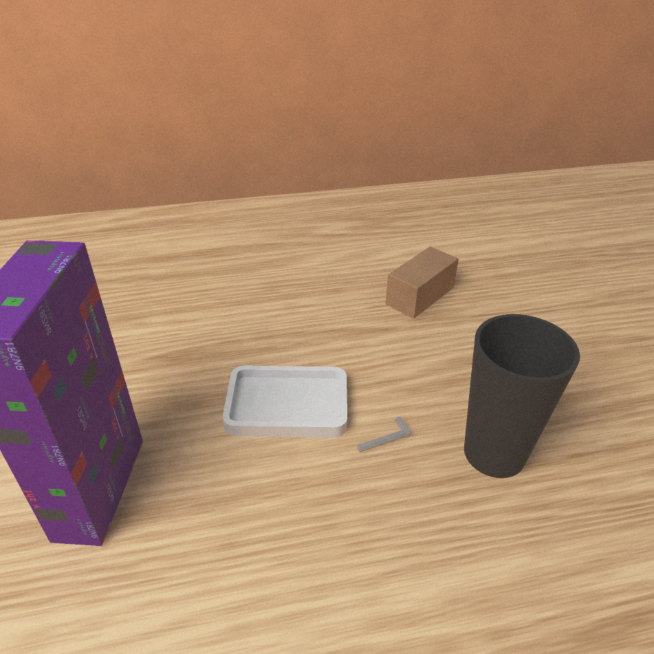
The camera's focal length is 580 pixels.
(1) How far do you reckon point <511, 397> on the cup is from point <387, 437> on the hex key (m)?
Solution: ~0.12 metres
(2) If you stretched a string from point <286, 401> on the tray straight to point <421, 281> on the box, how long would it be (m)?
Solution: ~0.186 metres
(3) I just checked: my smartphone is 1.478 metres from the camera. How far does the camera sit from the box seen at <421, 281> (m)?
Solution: ~0.576 metres
